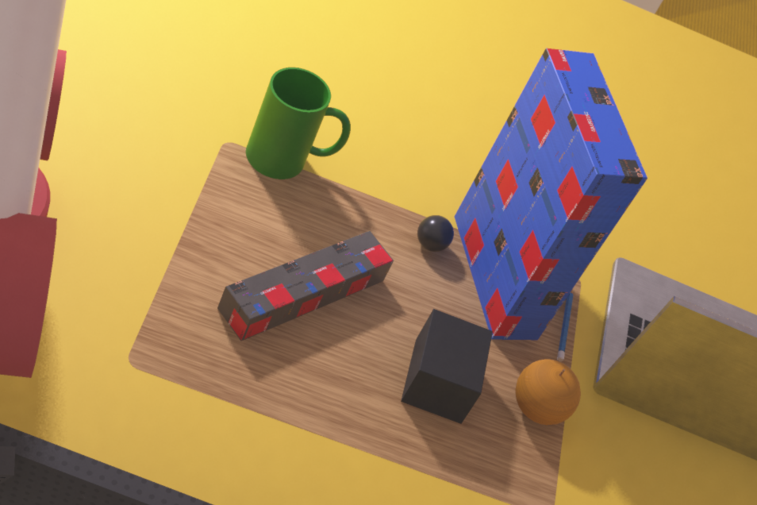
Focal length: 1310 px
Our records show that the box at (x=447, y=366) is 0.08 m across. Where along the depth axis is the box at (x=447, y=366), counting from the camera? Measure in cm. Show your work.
Physical span ≈ 8.0 cm (from the question)
Edges: (412, 353), (483, 379)
Apparent span = sqrt((483 - 412)^2 + (379 - 353)^2) = 76 px
Distance from the camera = focal length * physical span / apparent span = 1310 * 8.0 / 76 = 137.9 cm
